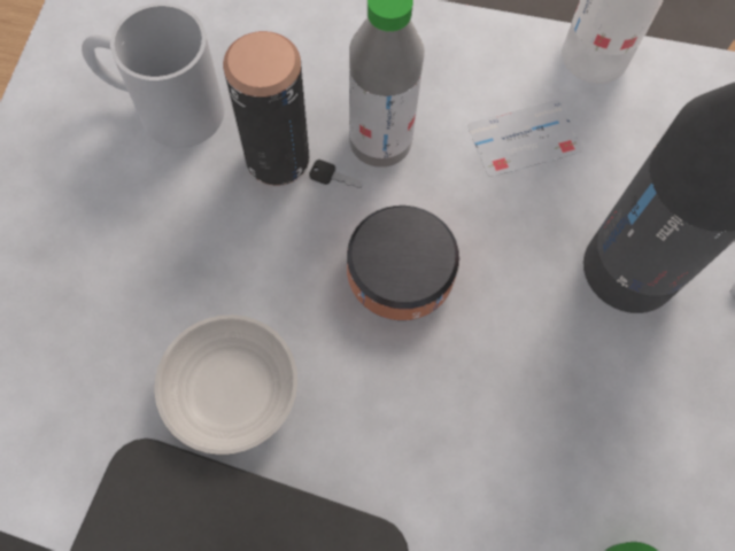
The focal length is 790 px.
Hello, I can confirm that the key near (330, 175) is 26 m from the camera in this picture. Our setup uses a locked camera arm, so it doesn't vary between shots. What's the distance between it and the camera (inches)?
26 m can't be right. It looks like about 25.6 in.
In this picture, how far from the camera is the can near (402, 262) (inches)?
23.1 in
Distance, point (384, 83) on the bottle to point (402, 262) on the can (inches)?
5.1 in
